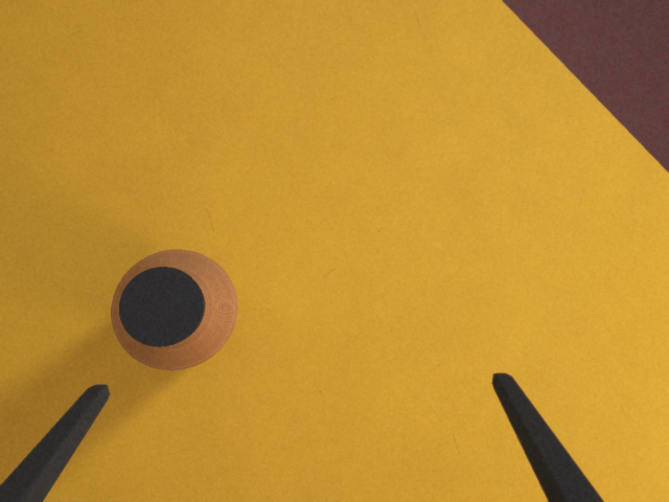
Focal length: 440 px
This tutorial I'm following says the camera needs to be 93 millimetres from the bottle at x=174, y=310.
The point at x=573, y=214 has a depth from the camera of 408 millimetres.
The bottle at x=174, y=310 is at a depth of 167 millimetres.
